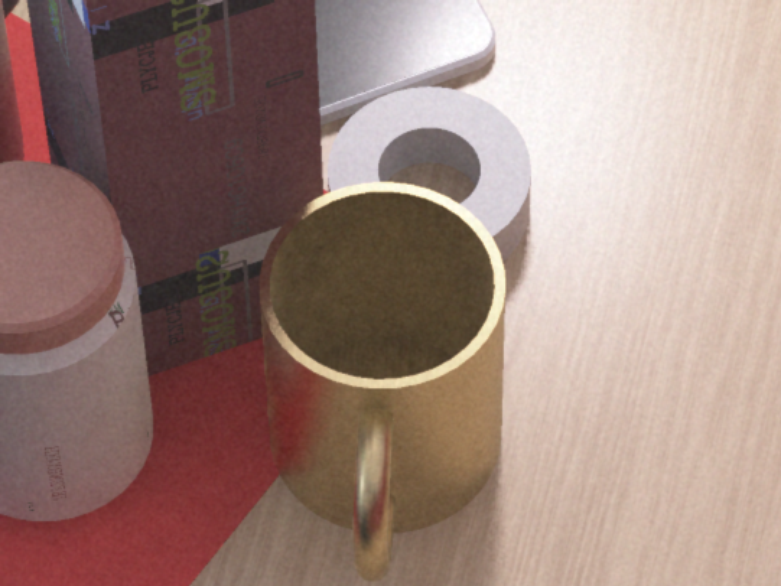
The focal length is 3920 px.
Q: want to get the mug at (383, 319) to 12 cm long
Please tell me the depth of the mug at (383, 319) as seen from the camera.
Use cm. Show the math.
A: True size ≈ 11.4 cm
Opposite edges: (382, 184), (382, 578)
Size in pixels = 578 - 184 = 394 px
Depth = focal length × true size / size in pixels = 3920 × 11.4 / 394 = 113.4 cm
